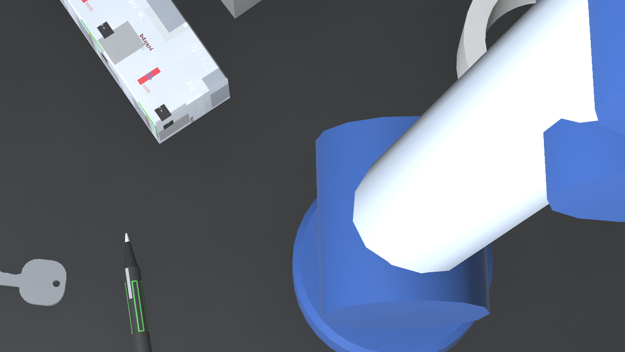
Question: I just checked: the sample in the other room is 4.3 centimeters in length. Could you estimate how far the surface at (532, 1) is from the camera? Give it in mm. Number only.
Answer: 1069

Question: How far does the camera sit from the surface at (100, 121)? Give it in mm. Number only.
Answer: 1053

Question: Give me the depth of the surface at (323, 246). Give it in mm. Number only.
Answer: 903

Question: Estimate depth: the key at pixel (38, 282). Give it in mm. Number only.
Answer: 1027

